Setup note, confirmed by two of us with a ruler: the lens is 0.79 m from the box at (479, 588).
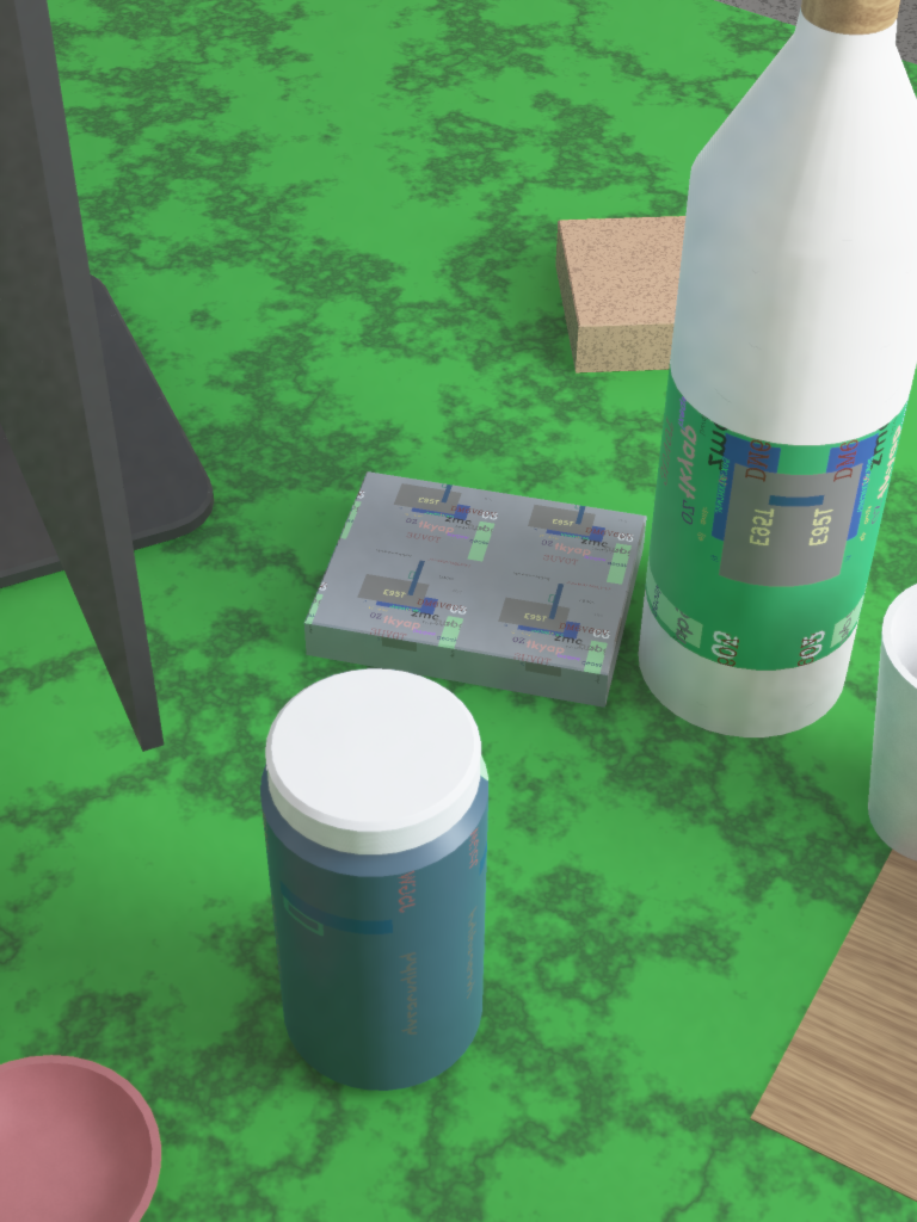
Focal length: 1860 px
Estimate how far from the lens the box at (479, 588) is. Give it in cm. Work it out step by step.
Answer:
Depth ≈ 79.0 cm (from the question)
There's nothing to calculate: the depth is 79.0 cm.
